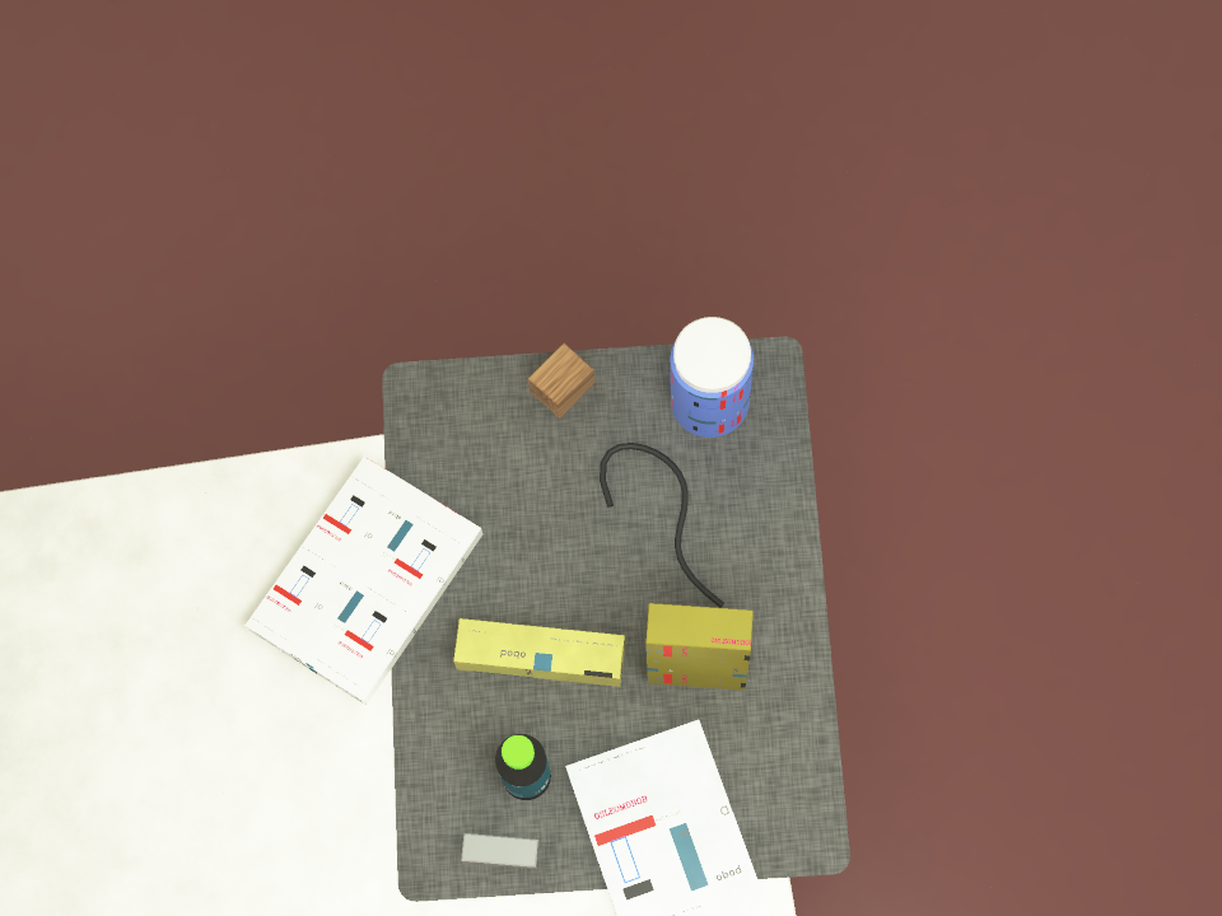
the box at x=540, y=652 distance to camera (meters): 2.21
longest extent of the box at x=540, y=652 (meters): 0.17
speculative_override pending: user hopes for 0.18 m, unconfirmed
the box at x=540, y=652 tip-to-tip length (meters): 0.17
